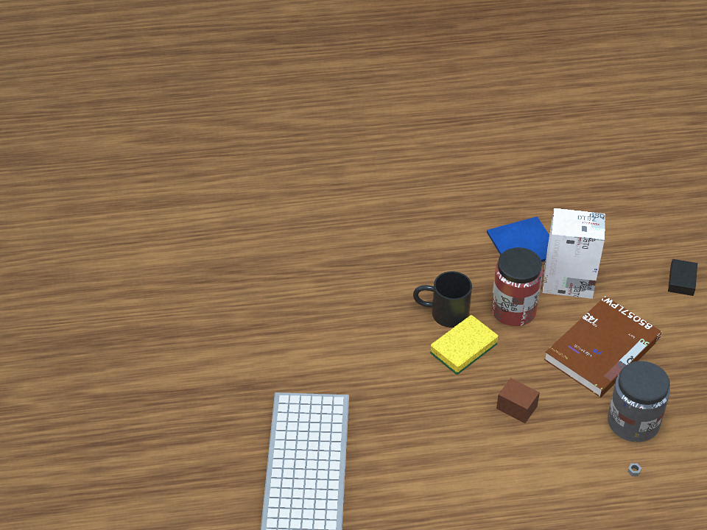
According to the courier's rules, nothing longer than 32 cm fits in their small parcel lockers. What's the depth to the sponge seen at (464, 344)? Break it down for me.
Real span ≈ 7.4 cm
Edges: (452, 329), (476, 360)
Span in the image = √((476 − 452)² + (360 − 329)²) = 39 px
Focal length ≈ 1290 px
Distance = focal length × real span ÷ span in the image = 1290 × 7.4 ÷ 39 = 244.8 cm
